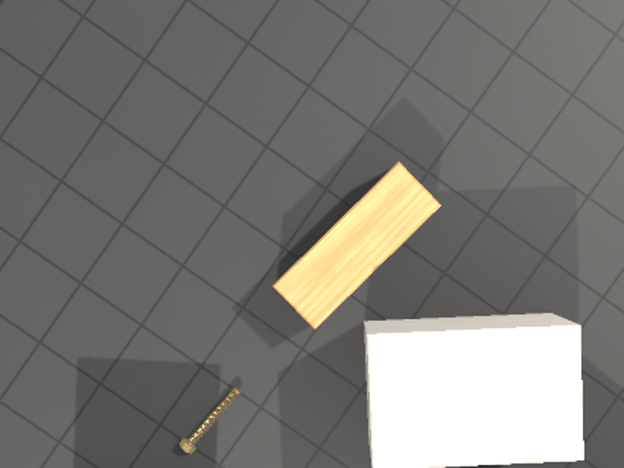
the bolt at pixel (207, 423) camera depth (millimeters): 275
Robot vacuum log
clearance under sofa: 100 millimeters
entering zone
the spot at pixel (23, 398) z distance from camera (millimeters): 281
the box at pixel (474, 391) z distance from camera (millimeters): 240
